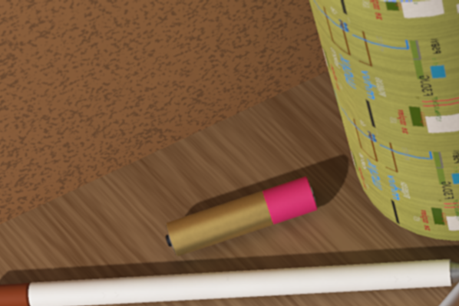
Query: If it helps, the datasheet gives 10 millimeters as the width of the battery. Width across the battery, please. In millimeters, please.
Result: 10
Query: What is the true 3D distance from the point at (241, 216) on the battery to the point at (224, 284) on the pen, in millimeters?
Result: 21
